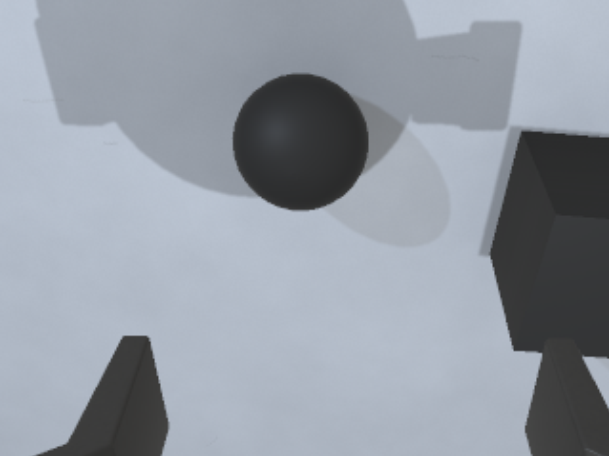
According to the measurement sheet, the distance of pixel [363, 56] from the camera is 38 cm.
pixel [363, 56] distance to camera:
38 cm.
